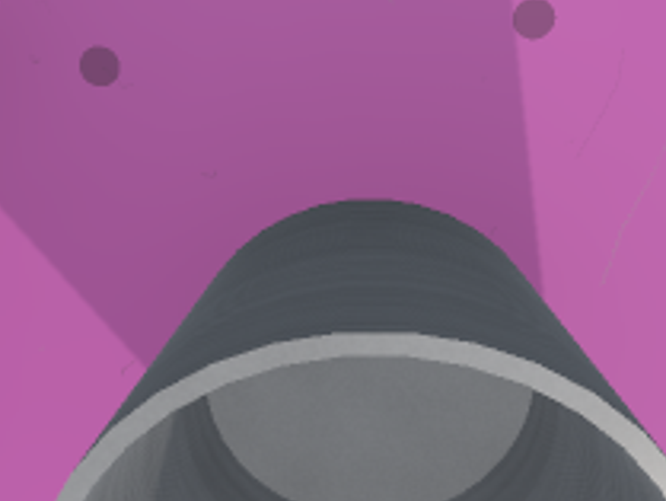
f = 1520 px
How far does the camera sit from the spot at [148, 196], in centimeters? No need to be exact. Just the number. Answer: 25
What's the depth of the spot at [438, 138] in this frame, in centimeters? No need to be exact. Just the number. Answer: 25
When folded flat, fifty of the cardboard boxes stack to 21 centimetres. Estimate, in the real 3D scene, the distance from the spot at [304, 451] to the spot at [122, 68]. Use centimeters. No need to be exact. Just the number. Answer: 7
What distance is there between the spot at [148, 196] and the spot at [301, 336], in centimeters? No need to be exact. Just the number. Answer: 8
